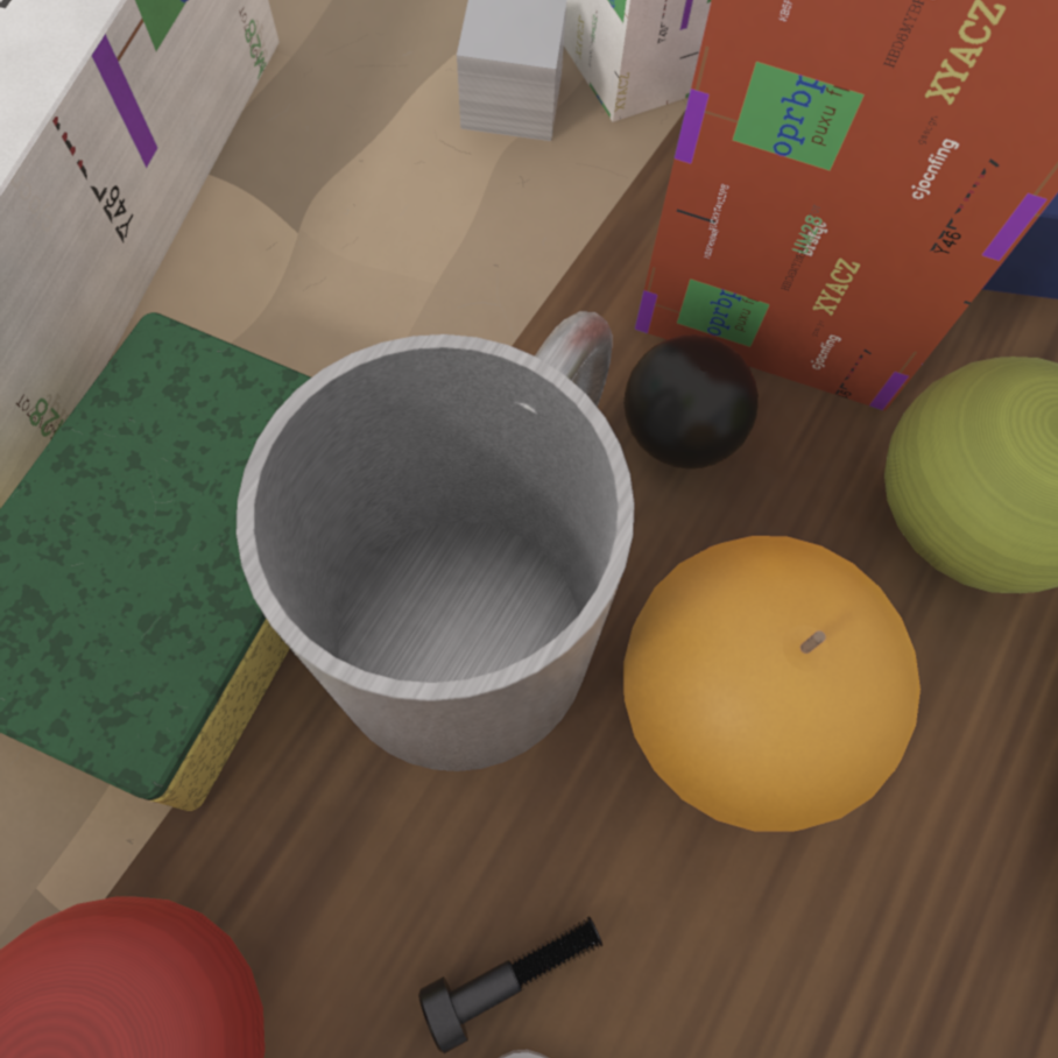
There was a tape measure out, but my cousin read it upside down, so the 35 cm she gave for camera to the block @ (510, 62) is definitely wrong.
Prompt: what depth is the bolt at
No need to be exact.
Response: 23 cm or so.

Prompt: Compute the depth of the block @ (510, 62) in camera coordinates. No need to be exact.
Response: I'd say 32 cm.

